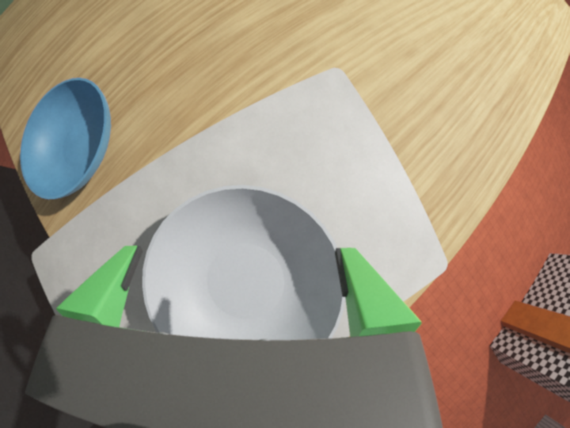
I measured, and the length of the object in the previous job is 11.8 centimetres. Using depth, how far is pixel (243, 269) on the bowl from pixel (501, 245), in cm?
around 142.1 centimetres
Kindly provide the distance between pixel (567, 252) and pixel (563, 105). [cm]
around 104.3 centimetres
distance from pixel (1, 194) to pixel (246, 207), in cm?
around 89.3 centimetres
